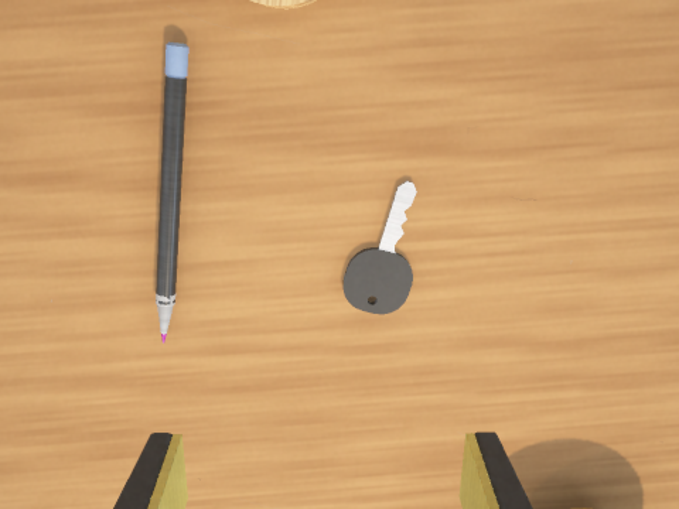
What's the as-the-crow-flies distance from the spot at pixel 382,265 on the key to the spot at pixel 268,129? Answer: 71 millimetres
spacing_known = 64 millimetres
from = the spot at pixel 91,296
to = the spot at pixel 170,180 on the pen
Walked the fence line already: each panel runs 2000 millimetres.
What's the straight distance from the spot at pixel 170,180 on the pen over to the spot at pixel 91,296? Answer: 64 millimetres
